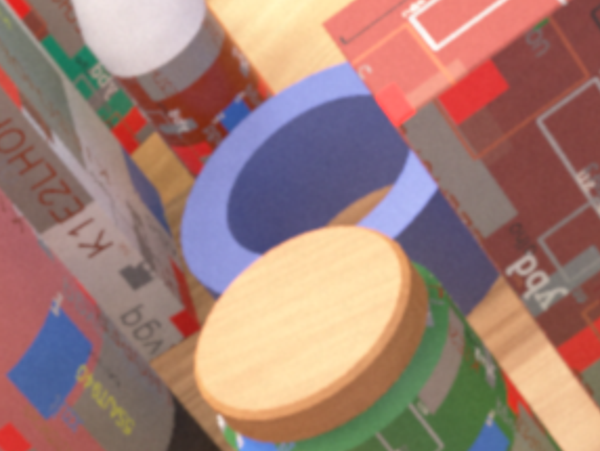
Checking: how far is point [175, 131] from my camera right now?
110 centimeters.
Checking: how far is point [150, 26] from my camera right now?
That's 106.8 centimeters.
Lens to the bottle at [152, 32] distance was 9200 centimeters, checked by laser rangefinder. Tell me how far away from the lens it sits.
9200 centimeters can't be right. It looks like about 106.8 centimeters.
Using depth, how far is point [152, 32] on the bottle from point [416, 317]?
roughly 27.7 centimeters
